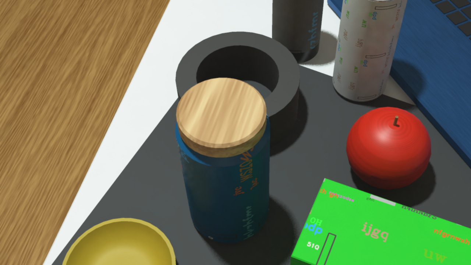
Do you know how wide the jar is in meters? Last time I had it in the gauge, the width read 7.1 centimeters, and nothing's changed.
0.071 meters
